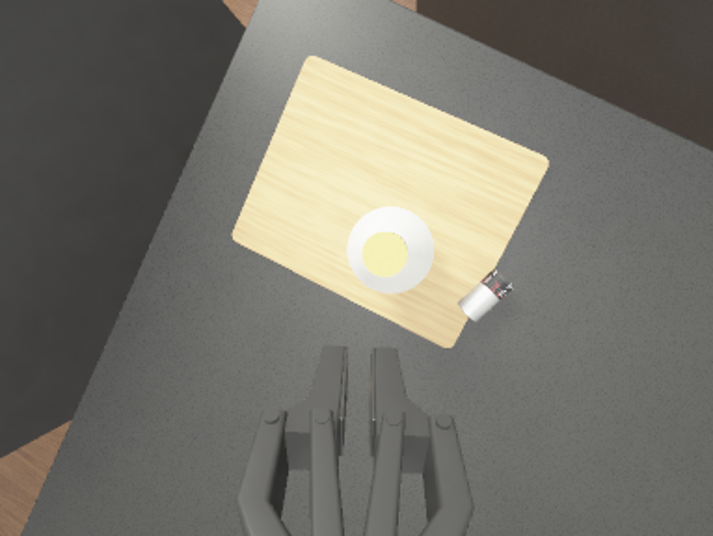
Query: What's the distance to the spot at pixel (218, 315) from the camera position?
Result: Roughly 43.8 centimetres.
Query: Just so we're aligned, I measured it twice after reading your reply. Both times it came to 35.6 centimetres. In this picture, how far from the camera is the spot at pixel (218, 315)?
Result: The stated value is 35.6 centimetres.
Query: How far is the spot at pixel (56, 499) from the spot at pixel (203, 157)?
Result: 39.1 centimetres
